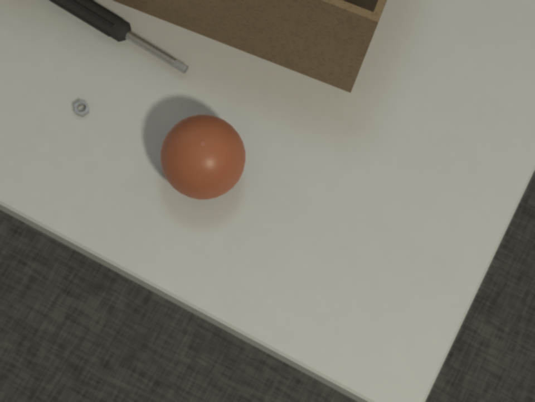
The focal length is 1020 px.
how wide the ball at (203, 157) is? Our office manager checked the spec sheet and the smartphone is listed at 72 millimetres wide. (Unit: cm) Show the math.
Depth ≈ 66.8 cm
Edge pixels: (160, 156), (244, 156)
Apparent size = 244 - 160 = 84 px
Real size = depth · apparent size / focal length = 66.8 · 84 / 1020 = 5.5 cm
